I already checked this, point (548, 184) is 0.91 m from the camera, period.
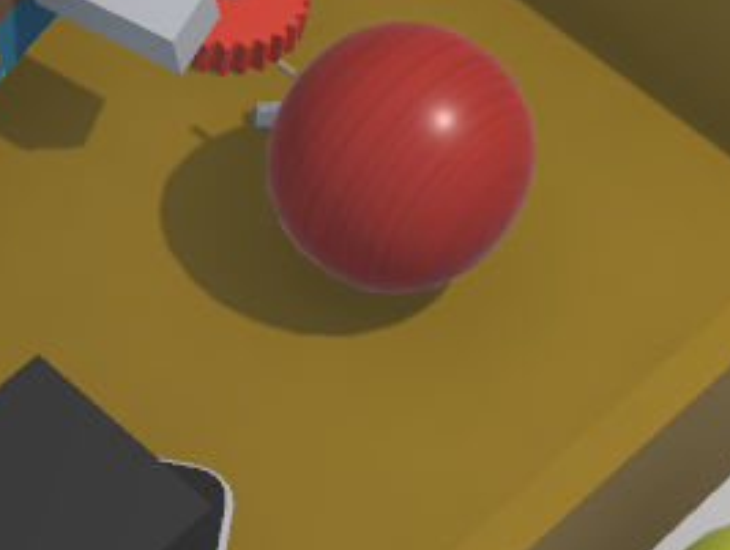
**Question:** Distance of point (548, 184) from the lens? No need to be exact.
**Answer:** You said it's 0.91 m.

